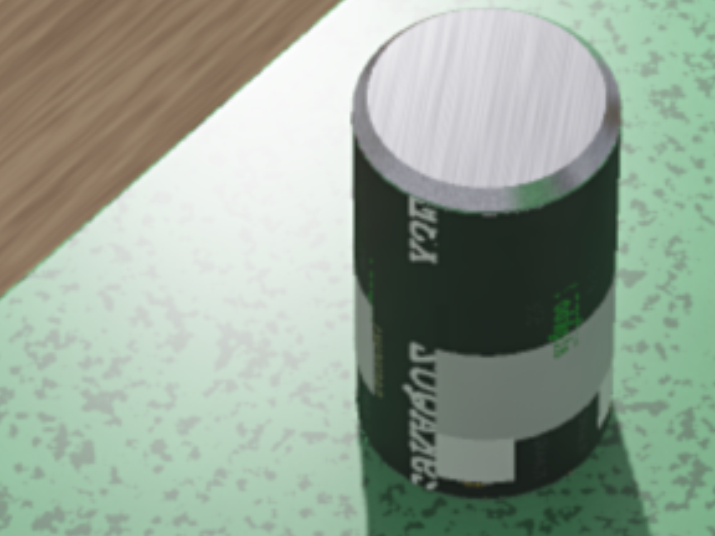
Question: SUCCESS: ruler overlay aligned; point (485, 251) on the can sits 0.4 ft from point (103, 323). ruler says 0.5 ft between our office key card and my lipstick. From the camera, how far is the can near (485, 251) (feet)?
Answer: 3.9 ft

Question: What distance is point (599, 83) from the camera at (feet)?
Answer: 3.9 ft

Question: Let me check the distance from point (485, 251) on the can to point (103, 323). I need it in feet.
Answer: 0.4 ft

